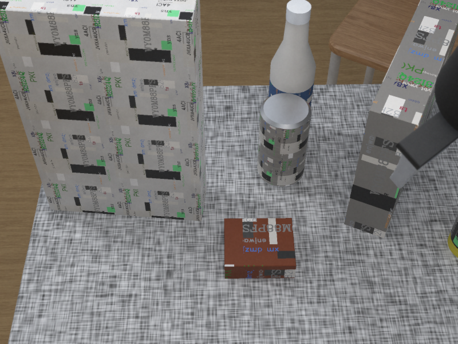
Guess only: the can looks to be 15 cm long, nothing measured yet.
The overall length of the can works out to 13 cm.
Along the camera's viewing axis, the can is 86 cm out.
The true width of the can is 6 cm.
